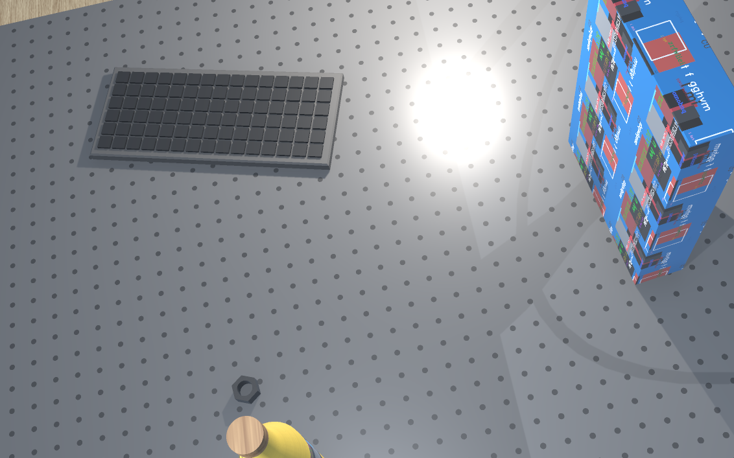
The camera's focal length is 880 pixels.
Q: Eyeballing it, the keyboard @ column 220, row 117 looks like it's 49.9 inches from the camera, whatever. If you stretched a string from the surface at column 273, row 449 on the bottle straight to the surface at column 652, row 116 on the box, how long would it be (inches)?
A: That's roughly 16.4 inches.
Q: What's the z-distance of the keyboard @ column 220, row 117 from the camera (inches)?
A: About 42.6 inches.
